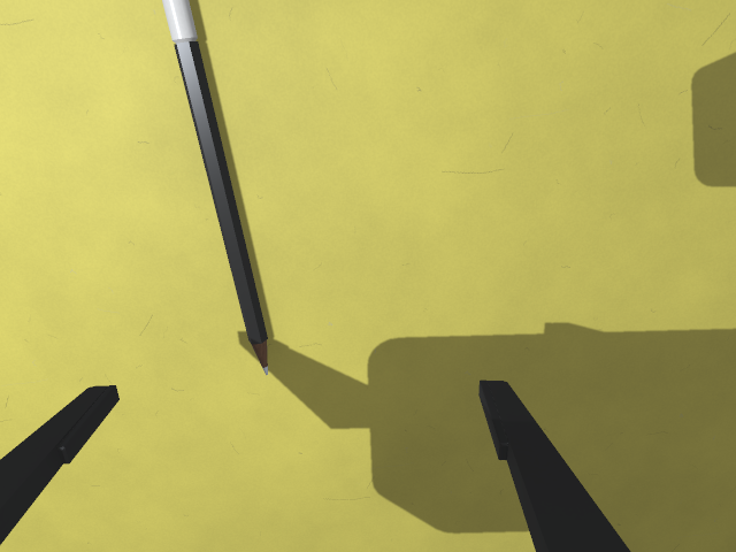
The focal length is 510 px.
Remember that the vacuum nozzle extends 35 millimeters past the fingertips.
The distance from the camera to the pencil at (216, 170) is 168 millimeters.
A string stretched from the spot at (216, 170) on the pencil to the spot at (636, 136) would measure 141 millimeters.
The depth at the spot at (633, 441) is 224 millimeters.
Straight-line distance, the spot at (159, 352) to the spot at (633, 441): 204 millimeters.
